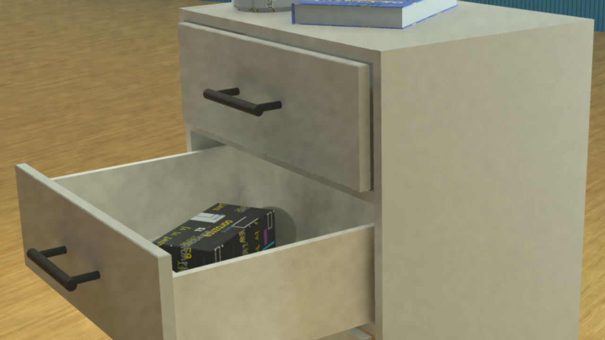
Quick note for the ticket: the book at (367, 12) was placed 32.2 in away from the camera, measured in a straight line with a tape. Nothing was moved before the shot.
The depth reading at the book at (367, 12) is 32.2 in.
